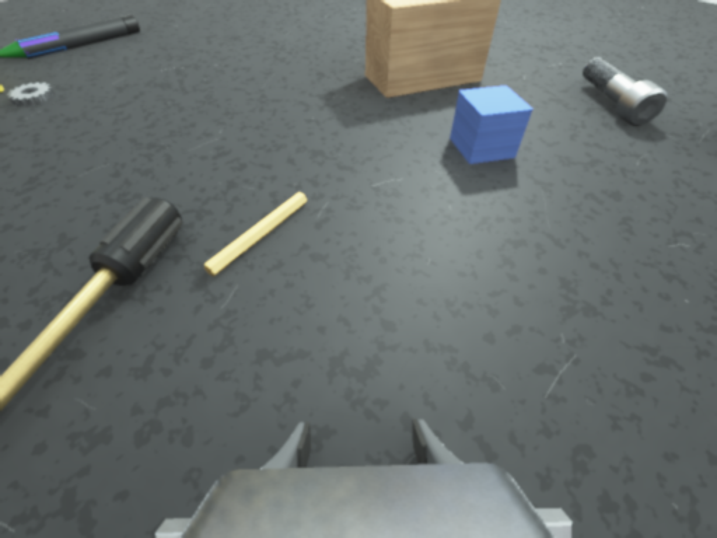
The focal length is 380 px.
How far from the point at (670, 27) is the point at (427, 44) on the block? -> Taking depth into account, the point at (427, 44) on the block and the point at (670, 27) are 0.397 m apart.
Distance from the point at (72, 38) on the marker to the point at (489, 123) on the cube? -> Straight-line distance, the point at (489, 123) on the cube to the point at (72, 38) on the marker: 0.458 m.
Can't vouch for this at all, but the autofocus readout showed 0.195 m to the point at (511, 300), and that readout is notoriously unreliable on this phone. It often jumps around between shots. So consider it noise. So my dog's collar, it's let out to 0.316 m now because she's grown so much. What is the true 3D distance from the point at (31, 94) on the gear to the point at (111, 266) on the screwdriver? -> Going straight from the point at (31, 94) on the gear to the point at (111, 266) on the screwdriver covers 0.272 m.
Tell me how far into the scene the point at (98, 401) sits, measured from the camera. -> The camera sees the point at (98, 401) at a depth of 0.163 m.
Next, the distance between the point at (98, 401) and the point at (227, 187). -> A straight line from the point at (98, 401) to the point at (227, 187) would be 0.152 m long.
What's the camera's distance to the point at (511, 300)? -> The range from the camera to the point at (511, 300) is 0.201 m.
